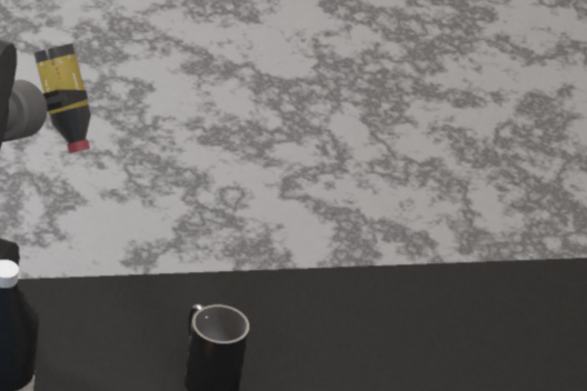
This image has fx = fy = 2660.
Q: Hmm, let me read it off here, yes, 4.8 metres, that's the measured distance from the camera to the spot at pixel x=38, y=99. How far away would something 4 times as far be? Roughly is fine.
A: 19.2 metres
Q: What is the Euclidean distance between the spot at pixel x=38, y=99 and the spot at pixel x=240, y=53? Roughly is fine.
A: 2.7 metres
